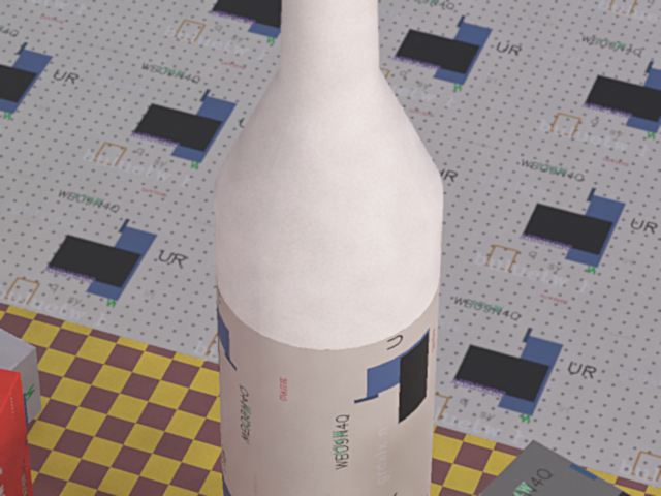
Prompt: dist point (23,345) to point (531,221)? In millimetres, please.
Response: roughly 1494 mm

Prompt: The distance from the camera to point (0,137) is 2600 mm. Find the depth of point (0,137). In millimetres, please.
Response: 2600 mm

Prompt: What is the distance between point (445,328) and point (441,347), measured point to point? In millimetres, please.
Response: roughly 24 mm

